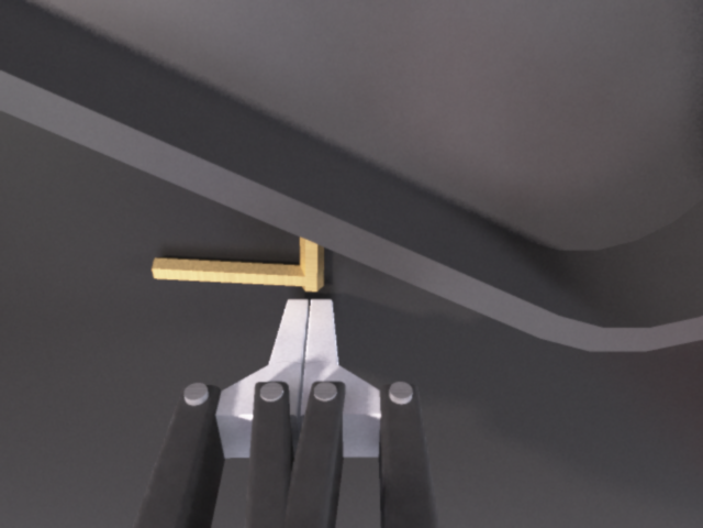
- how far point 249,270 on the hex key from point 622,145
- 8.9 cm
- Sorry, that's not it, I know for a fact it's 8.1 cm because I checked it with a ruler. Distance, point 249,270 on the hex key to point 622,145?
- 8.1 cm
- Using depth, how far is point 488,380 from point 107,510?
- 14.1 cm
